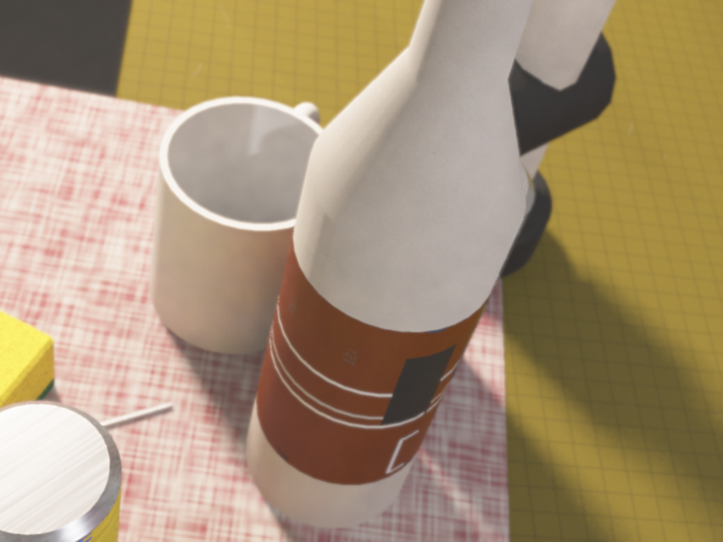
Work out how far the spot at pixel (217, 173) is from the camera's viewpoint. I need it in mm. 563 mm
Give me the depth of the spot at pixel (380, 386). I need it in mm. 416 mm
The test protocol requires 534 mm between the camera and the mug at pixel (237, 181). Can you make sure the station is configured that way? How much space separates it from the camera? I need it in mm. 572 mm
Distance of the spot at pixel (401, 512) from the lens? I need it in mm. 516 mm
